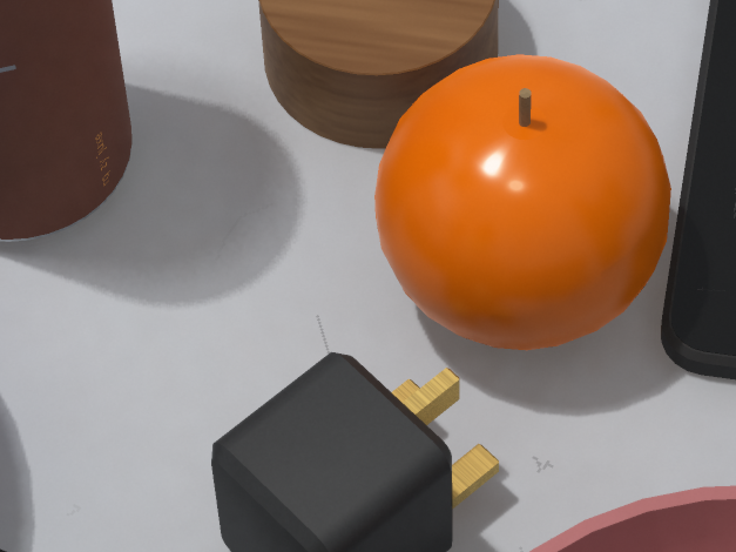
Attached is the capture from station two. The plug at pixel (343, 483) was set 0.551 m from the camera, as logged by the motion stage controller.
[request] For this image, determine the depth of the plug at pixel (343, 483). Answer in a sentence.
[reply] Measured from the camera, the plug at pixel (343, 483) is 0.551 m away.
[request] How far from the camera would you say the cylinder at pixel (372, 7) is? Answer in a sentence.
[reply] The distance from the camera to the cylinder at pixel (372, 7) is 0.624 m.
